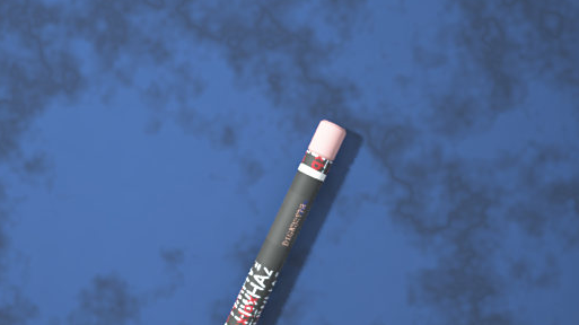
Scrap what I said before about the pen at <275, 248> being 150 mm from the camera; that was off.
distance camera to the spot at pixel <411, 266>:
191 mm
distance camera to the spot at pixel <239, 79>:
190 mm
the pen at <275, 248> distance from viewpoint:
181 mm
